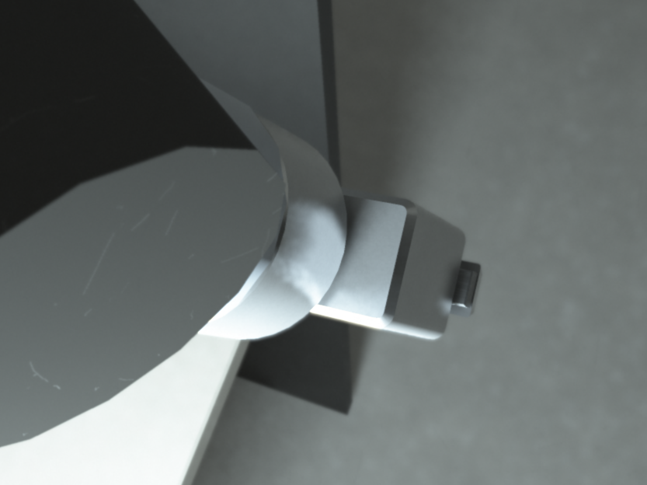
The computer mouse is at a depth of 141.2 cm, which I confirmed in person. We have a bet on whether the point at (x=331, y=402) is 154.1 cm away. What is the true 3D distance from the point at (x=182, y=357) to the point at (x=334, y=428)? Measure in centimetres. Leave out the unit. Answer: 73.4
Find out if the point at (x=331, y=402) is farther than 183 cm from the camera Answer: no
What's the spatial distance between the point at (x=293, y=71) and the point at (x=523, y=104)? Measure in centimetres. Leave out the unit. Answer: 98.4
